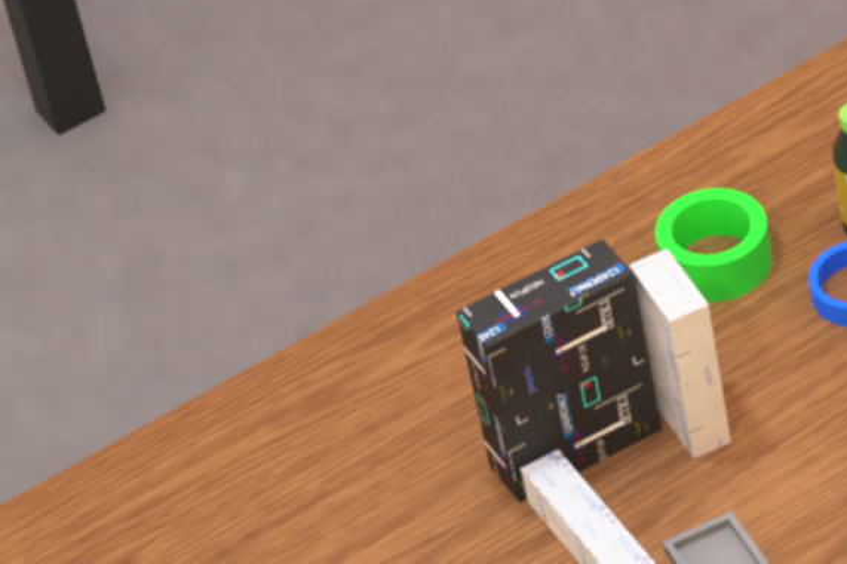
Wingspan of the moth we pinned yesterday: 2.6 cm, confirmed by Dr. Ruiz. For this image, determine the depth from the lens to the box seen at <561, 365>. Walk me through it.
Physical size ~ 16.5 cm
Edges: (478, 411), (643, 330)
Size in the image = sqrt((643 - 478)**2 + (411 - 330)**2) = 184 px
Focal length ~ 4530 px
Distance = focal length * physical size / size in the image = 4530 * 16.5 / 184 = 406.2 cm
